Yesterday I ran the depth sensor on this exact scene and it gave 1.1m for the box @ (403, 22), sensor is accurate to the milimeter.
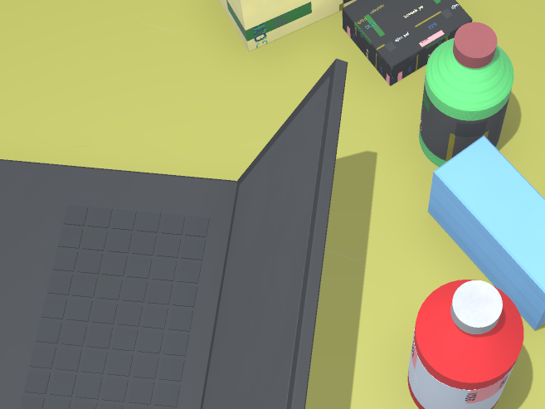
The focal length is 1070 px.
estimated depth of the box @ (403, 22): 1.1m
